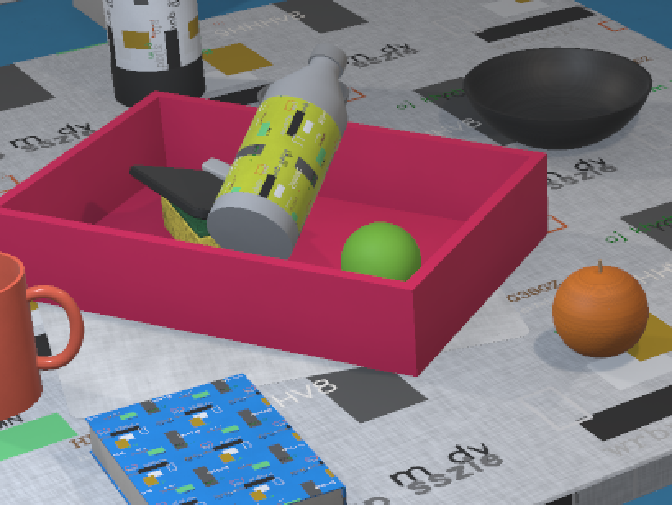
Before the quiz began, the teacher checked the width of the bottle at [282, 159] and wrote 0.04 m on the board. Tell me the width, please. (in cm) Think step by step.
Actual span = 4.0 cm (as stated)
Answer: 4.0 cm
